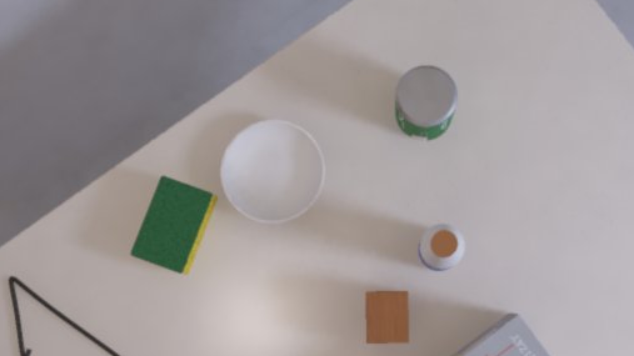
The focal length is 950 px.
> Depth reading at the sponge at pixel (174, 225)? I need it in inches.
45.9
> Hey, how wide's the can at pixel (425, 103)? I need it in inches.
2.8
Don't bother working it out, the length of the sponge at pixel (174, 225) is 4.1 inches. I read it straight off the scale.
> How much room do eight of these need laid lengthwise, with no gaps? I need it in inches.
32.8
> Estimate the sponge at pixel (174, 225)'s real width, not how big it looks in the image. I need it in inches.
2.8
